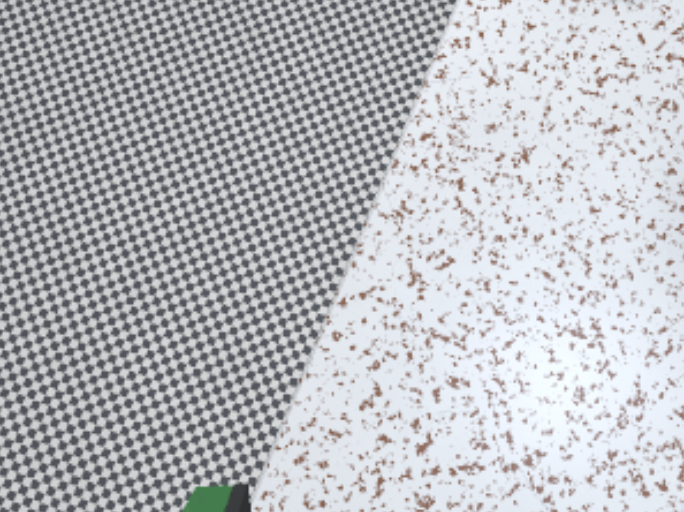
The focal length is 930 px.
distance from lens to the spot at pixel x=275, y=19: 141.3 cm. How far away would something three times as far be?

423.9 cm

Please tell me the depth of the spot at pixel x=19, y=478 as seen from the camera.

around 131.5 cm

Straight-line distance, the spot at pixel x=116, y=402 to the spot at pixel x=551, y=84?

around 101.6 cm

